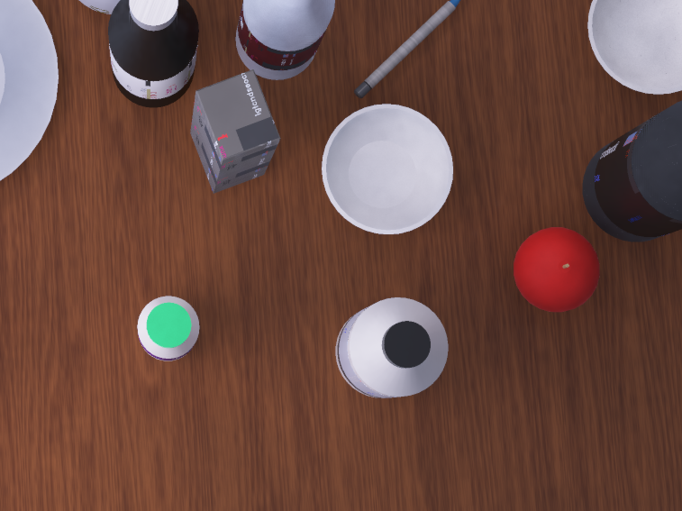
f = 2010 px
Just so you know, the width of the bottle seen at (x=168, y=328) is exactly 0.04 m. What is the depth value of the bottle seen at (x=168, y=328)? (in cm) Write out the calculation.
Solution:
Physical size = 4.0 cm (from the question)
Endpoints: (138, 328), (198, 328)
Size in pixels = 198 − 138 = 60 px
Depth = focal length × physical size / size in pixels = 2010 × 4.0 / 60 = 134.0 cm
